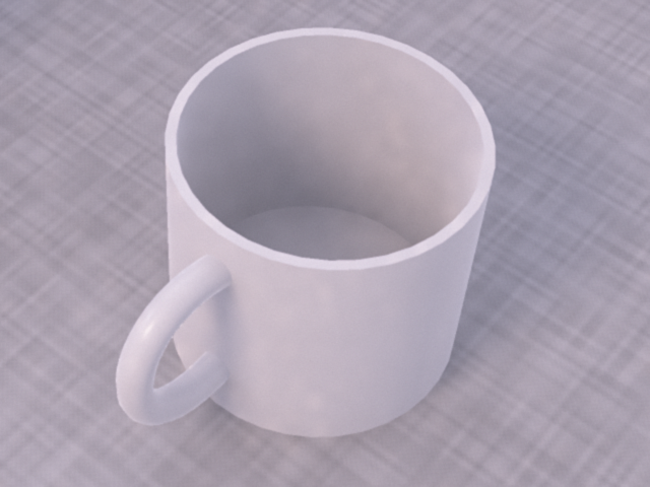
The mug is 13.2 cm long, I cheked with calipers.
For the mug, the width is 9.4 cm.
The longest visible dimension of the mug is 13.2 cm.
